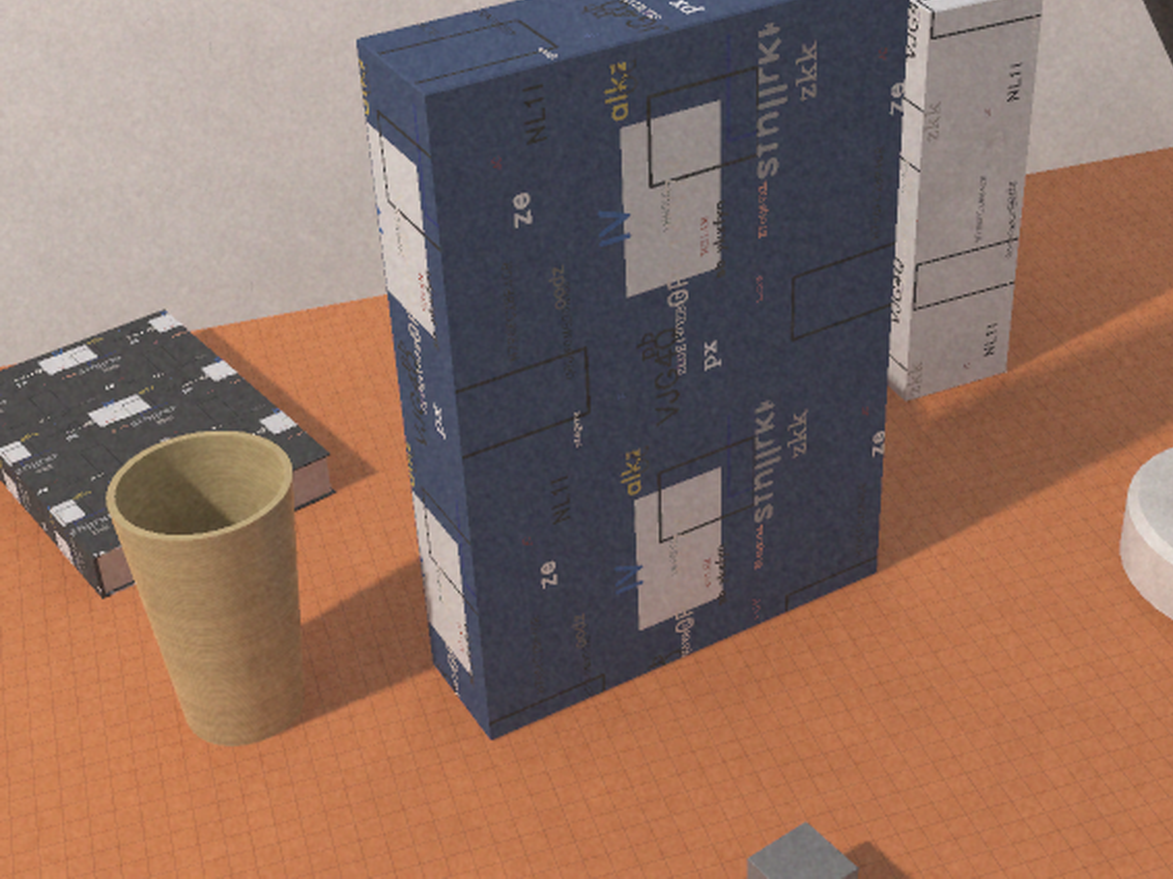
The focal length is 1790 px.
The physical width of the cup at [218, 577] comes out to 59 millimeters.
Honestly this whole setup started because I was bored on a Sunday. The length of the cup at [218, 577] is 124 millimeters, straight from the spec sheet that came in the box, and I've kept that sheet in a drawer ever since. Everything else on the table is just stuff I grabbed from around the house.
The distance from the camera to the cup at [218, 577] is 656 millimeters.
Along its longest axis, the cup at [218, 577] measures 124 millimeters.
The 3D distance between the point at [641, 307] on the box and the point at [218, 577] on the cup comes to 184 millimeters.
